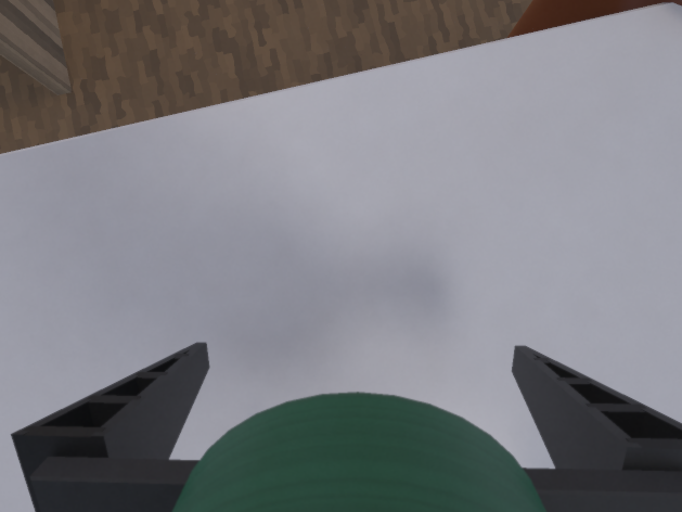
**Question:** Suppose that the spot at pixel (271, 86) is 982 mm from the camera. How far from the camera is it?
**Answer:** 982 mm

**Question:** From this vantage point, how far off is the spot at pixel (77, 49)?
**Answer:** 979 mm

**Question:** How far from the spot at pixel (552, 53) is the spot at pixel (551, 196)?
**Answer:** 59 mm

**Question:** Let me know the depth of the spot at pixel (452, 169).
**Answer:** 163 mm

